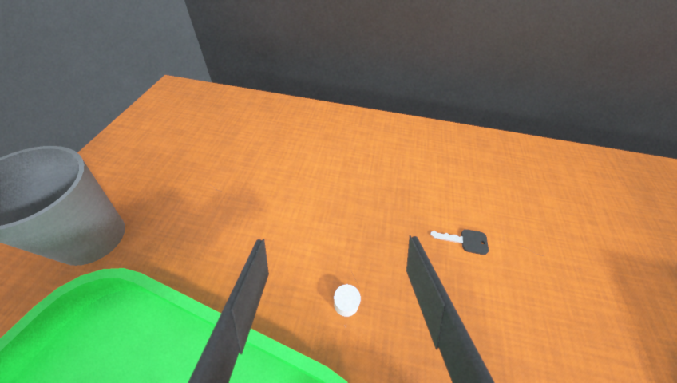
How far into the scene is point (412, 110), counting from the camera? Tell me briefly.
Maybe 50.2 centimeters.

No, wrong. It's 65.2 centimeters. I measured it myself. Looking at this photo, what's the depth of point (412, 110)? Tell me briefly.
65.2 centimeters, as you mentioned.

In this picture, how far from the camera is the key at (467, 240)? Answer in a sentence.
The camera is 33.8 centimeters from the key at (467, 240).

